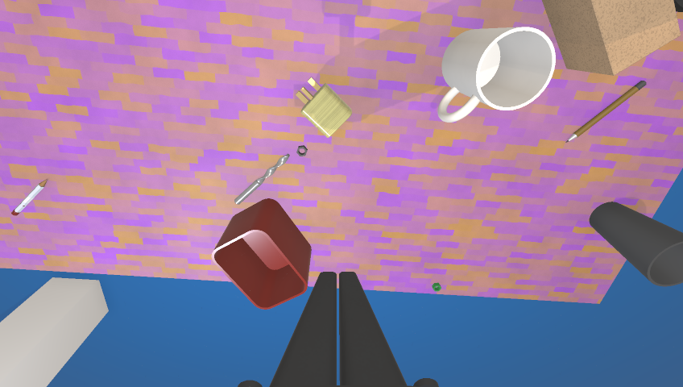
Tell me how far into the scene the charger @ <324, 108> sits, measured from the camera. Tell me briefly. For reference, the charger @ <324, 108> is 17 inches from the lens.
The depth is 17 inches.

